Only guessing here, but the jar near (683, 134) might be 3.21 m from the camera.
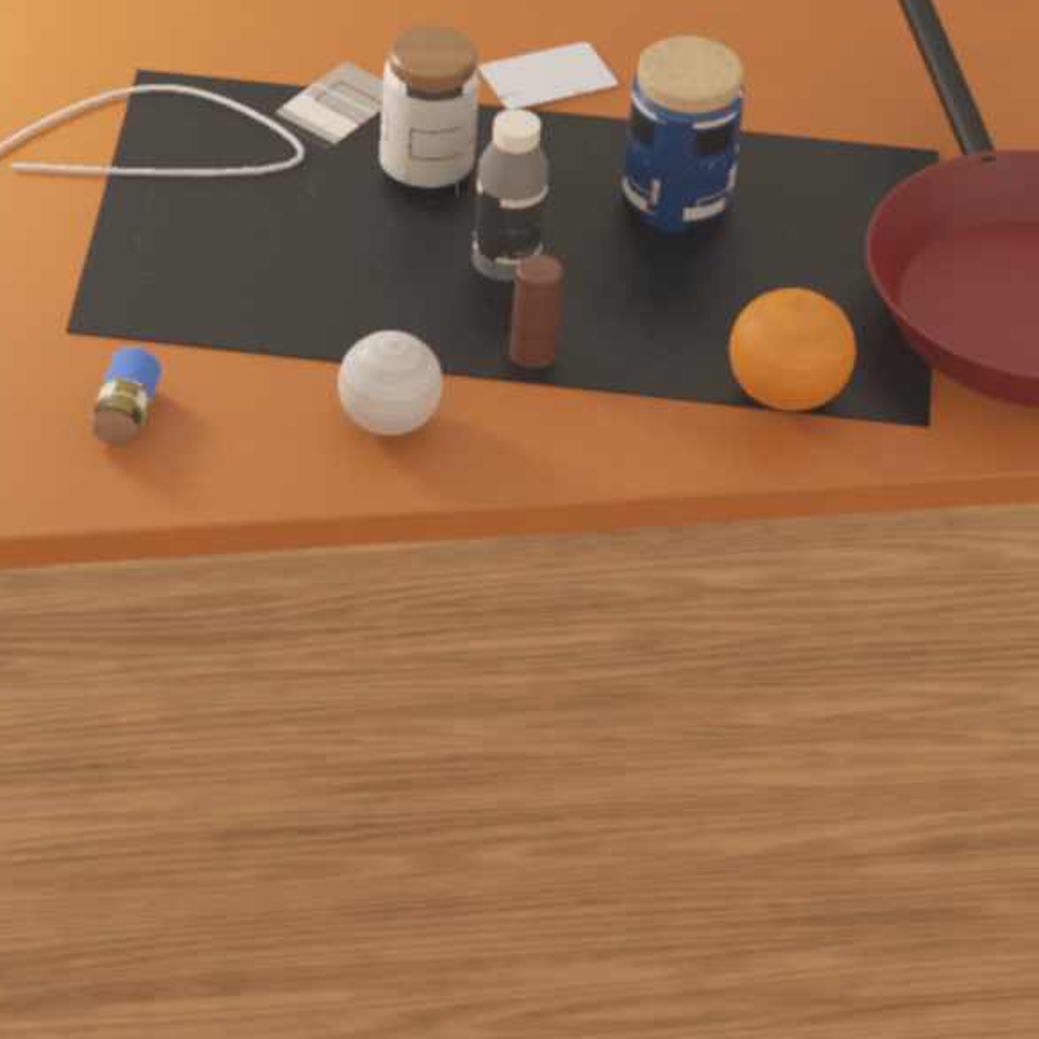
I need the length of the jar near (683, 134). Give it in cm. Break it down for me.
Depth ~ 286.2 cm
Opposite edges: (672, 230), (694, 39)
Apparent size = sqrt((694 - 672)**2 + (230 - 39)**2) = 192 px
Focal length ~ 4230 px
Real size = depth * apparent size / focal length = 286.2 * 192 / 4230 = 13.0 cm
